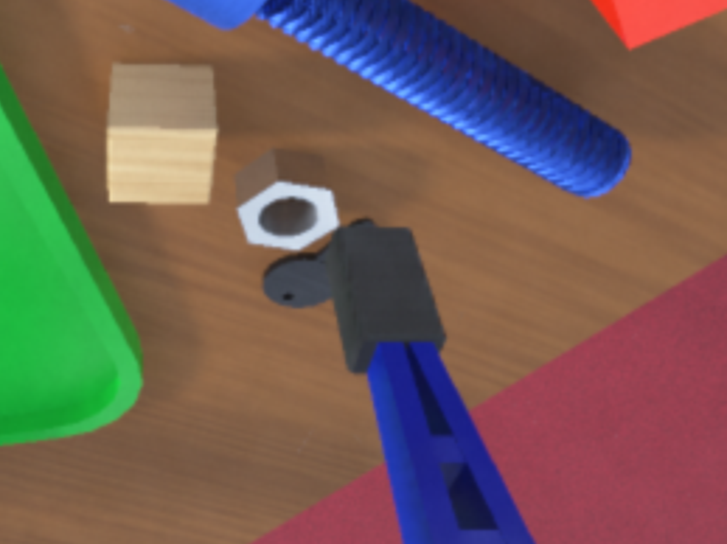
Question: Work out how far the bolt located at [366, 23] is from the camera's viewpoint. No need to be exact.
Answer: 16 cm

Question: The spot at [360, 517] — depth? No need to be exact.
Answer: 213 cm

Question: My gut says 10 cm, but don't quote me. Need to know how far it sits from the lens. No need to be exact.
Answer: 213 cm

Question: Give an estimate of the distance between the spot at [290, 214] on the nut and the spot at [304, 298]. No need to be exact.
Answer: 5 cm

